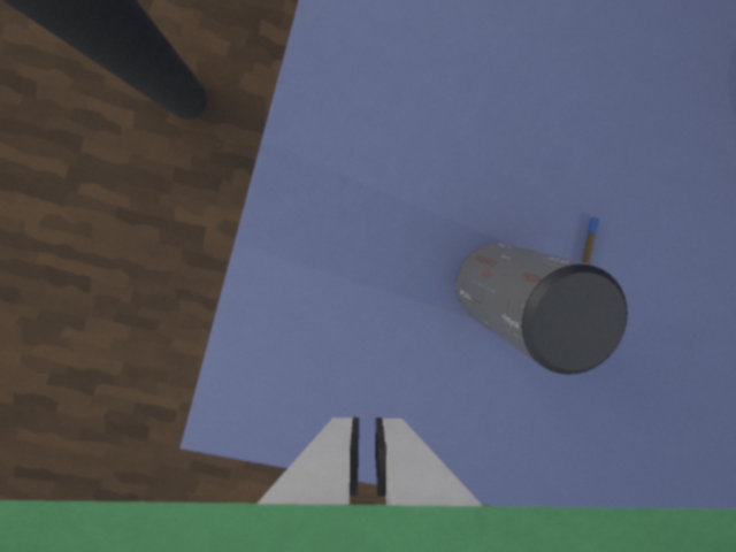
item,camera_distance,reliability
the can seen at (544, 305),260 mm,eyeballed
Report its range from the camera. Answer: 287 mm
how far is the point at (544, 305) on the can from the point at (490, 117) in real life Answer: 169 mm
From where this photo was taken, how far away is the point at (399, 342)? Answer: 406 mm
